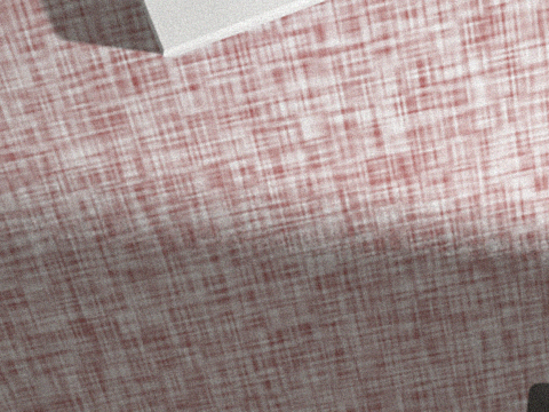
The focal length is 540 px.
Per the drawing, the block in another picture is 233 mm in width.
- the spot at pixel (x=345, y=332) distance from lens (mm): 177
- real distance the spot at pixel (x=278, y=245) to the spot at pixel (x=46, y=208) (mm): 72
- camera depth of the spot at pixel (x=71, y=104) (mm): 161
